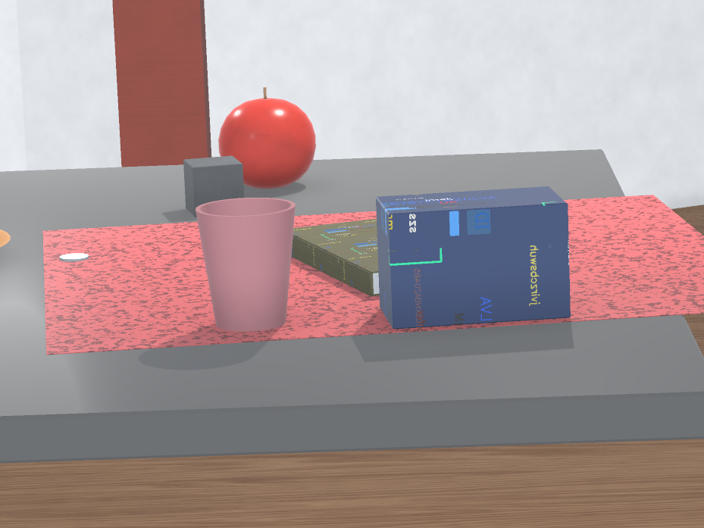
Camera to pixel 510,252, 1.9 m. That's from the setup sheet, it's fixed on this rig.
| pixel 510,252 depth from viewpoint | 1.9 m. |
